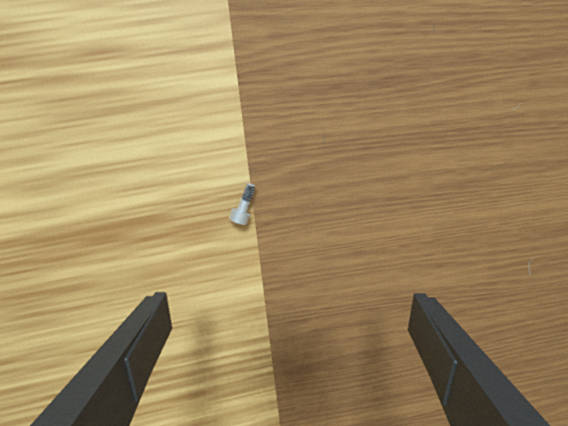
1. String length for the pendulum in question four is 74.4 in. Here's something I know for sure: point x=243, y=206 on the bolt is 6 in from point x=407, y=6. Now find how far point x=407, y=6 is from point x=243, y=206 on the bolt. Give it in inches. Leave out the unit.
6
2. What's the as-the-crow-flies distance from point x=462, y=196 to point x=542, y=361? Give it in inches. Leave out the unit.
6.1
